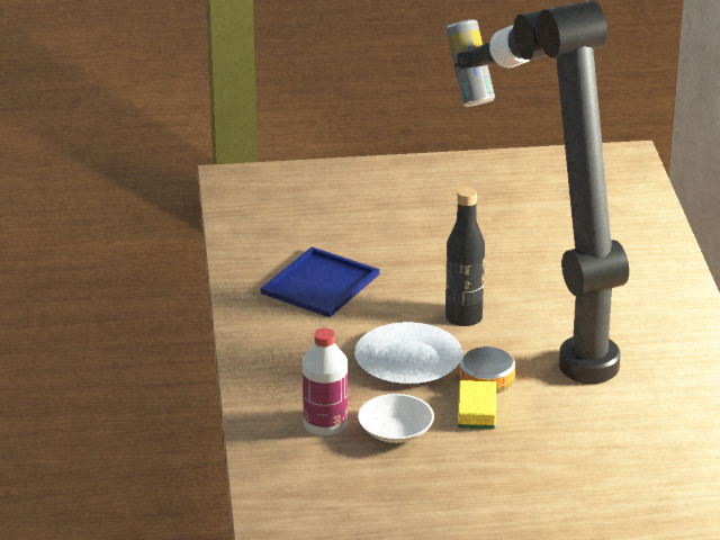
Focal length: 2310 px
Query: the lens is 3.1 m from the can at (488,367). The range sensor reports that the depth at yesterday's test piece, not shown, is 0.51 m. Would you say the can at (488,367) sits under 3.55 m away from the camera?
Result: Yes.
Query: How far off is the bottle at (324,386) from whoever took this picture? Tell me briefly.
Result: 2.98 m.
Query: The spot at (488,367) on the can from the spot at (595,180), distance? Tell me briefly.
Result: Straight line: 0.3 m.
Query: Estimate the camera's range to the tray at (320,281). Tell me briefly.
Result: 3.33 m.
